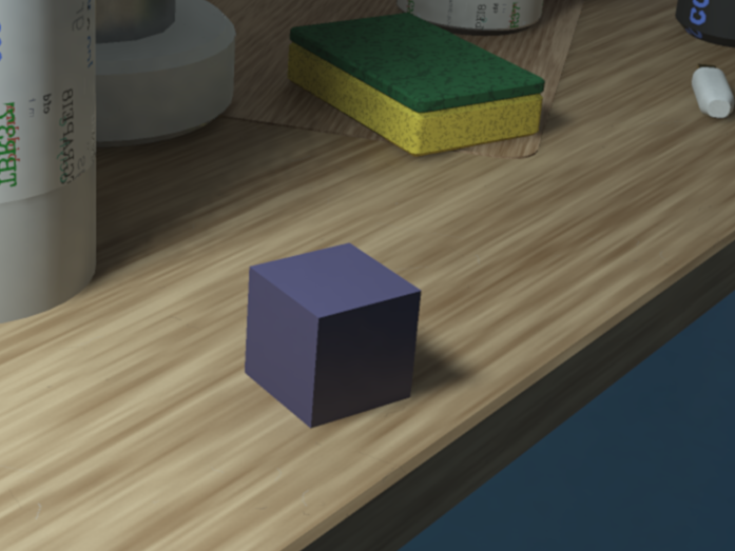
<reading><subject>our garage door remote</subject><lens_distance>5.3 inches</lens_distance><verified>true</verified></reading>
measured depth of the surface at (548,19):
31.2 inches
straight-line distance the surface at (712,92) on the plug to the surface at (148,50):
9.8 inches
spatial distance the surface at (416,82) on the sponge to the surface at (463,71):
1.1 inches
